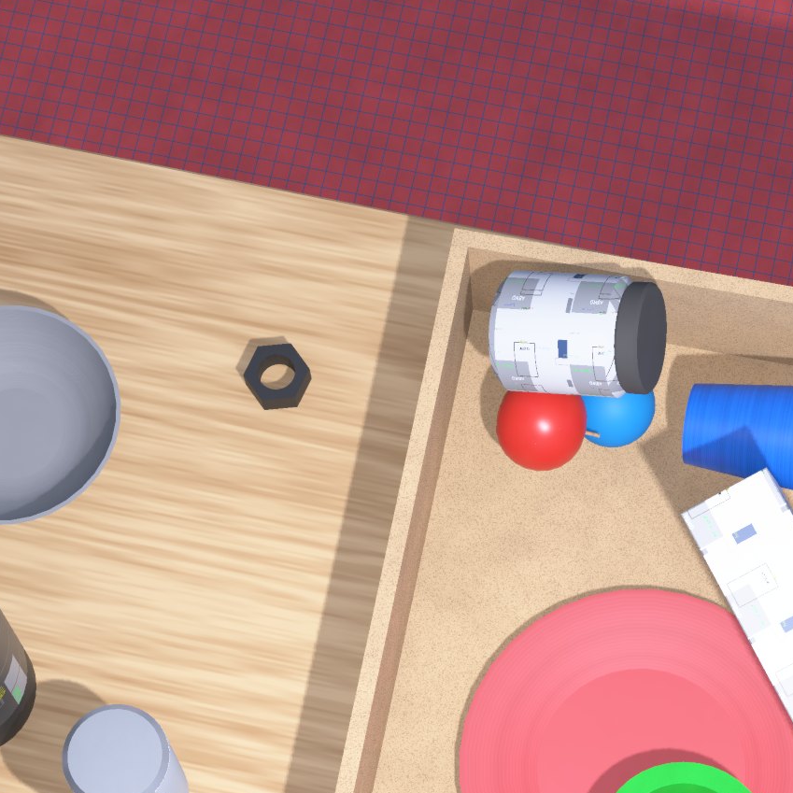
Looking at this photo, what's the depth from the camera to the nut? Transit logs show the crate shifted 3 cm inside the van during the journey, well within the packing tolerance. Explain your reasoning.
Actual size ≈ 4.3 cm
Edge pixels: (245, 379), (310, 373)
Size in the image = √((310 - 245)² + (379 - 373)²) = 65 px
Focal length ≈ 3420 px
Depth = focal length · actual size / size in the image = 3420 · 4.3 / 65 = 226.2 cm
